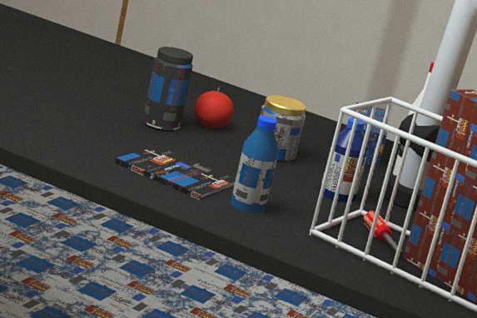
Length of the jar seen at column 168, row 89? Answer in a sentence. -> The longest visible dimension of the jar seen at column 168, row 89 is 0.15 m.
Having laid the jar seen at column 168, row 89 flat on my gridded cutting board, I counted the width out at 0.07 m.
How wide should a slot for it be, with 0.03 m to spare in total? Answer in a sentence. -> It works out to 0.1 m.
